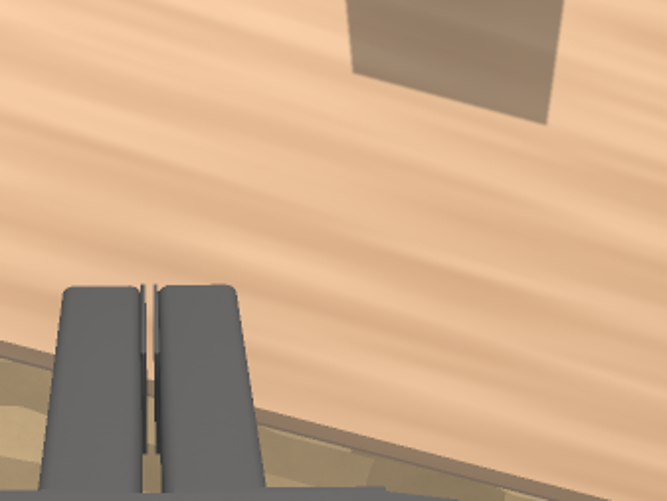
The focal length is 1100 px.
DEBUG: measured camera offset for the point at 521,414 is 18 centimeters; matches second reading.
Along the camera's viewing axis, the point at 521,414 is 18 centimeters out.
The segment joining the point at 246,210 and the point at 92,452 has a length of 6.1 centimeters.
